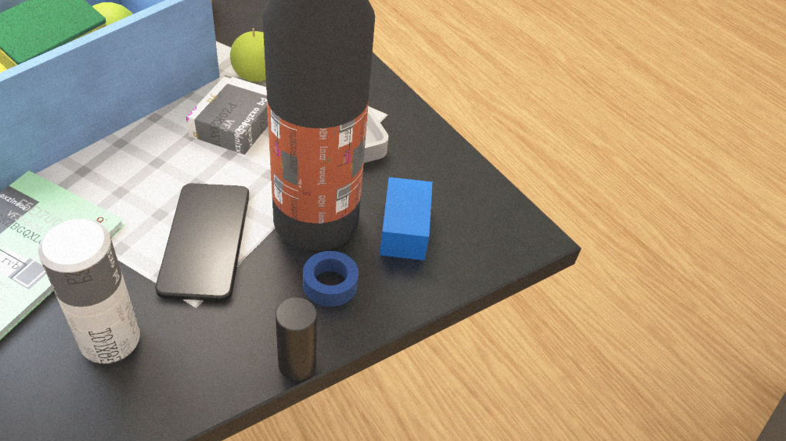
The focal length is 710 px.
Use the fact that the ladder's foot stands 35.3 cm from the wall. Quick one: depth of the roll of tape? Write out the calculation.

Actual size ≈ 5.0 cm
Endpoints: (303, 278), (357, 278)
Apparent size = 357 - 303 = 54 px
Depth = focal length × actual size / apparent size = 710 × 5.0 / 54 = 65.7 cm
